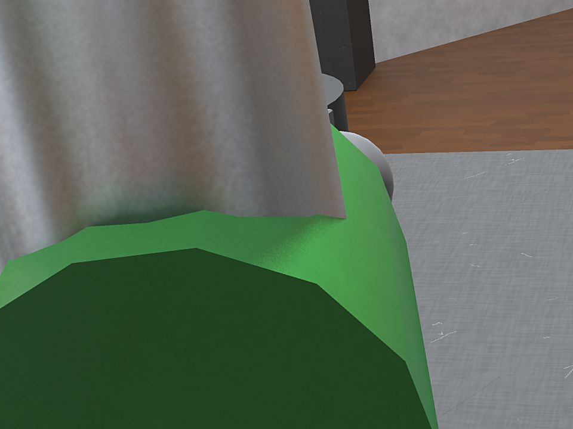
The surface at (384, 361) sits 24 centimetres from the camera.
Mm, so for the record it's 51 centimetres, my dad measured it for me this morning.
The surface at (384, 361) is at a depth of 51 centimetres.
